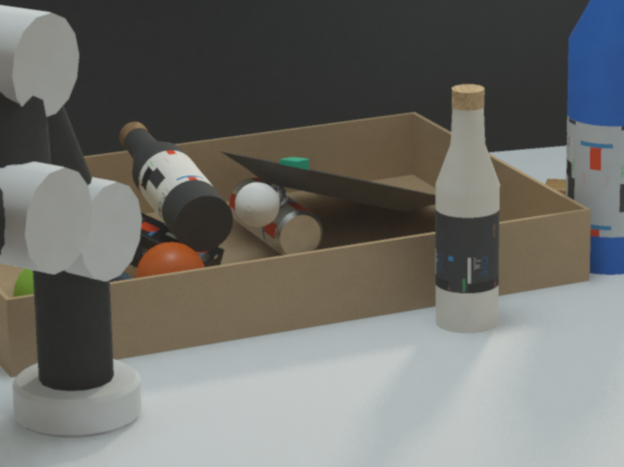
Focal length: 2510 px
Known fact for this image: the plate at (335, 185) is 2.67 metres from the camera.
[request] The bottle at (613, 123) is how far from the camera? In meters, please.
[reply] 2.61 metres.
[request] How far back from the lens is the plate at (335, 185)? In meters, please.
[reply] 2.67 metres.
